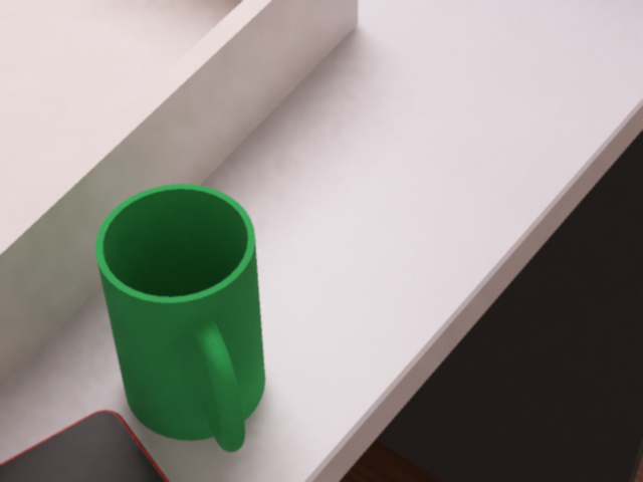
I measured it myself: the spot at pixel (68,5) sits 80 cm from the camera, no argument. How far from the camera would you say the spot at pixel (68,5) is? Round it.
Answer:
The distance from the camera to the spot at pixel (68,5) is 80 cm.
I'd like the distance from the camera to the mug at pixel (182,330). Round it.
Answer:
Measured from the camera, the mug at pixel (182,330) is 53 cm away.
